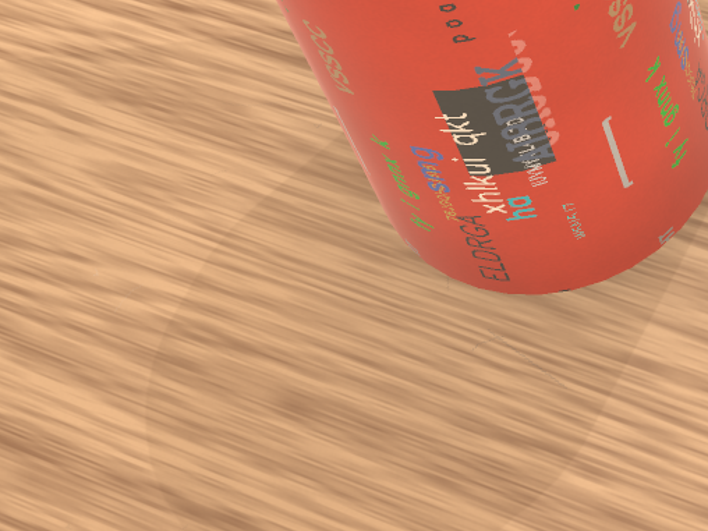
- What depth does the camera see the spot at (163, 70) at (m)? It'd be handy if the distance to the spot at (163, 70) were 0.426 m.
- about 0.56 m
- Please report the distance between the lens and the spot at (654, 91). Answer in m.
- about 0.464 m
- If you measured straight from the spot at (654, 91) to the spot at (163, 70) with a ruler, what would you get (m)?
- about 0.135 m
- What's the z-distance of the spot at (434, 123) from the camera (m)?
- about 0.45 m
